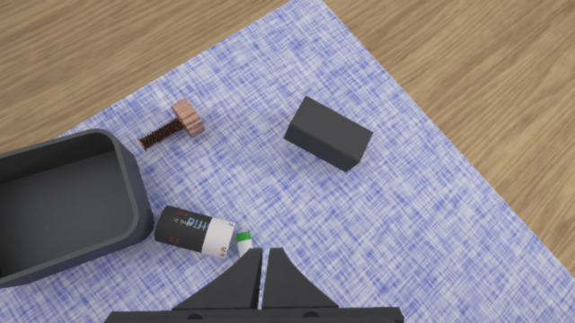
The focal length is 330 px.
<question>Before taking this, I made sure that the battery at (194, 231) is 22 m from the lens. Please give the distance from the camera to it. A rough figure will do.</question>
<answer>About 22 centimeters, going by the photo. Is 22 m a typo?</answer>
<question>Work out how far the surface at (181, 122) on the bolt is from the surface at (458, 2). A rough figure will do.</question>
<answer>It's about 146 centimeters.</answer>
